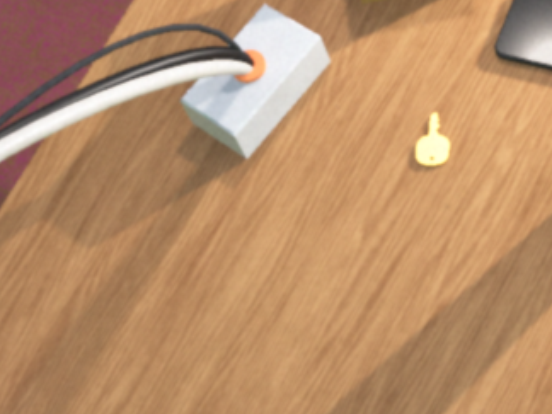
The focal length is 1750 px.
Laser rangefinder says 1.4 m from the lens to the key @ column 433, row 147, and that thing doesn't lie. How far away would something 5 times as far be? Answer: 7 m
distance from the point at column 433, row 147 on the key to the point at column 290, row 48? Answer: about 0.14 m
